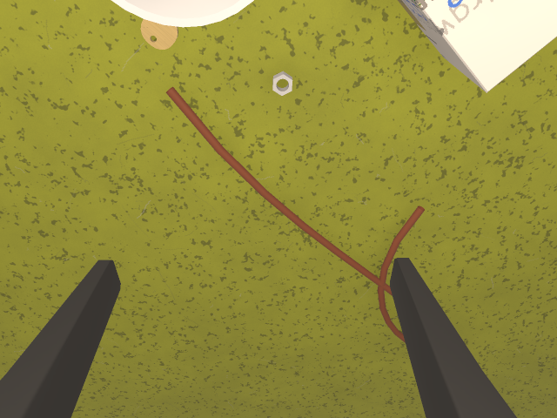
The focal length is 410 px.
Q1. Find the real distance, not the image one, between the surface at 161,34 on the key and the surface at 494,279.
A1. 14.4 inches.

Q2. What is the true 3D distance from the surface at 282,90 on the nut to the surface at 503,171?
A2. 7.5 inches.

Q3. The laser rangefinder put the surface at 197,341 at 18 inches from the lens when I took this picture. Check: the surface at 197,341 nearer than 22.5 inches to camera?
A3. Yes.

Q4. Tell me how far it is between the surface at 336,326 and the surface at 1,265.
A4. 13.3 inches.

